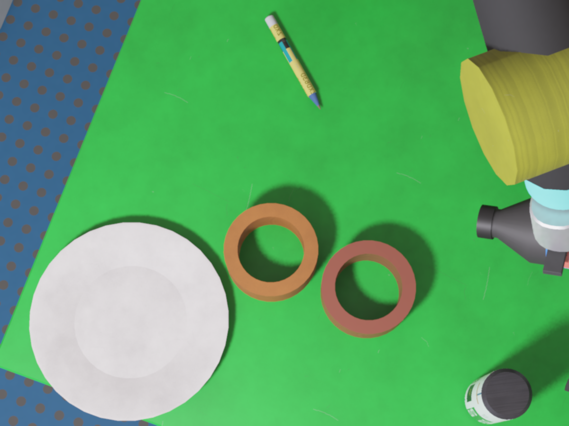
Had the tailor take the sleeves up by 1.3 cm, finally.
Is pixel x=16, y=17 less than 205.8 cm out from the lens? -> No
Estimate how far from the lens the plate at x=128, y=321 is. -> Roughly 141.8 cm
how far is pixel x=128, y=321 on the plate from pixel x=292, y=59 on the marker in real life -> Roughly 36.8 cm
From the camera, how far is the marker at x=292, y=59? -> Roughly 147.3 cm
